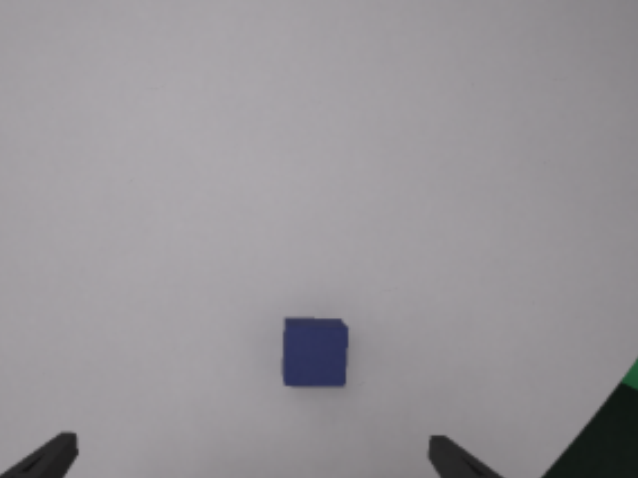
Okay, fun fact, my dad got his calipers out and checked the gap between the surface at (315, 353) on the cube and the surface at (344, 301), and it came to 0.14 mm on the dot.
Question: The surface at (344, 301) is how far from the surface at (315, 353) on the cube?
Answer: Roughly 37 mm. The 0.14 mm figure must have the wrong number or unit.

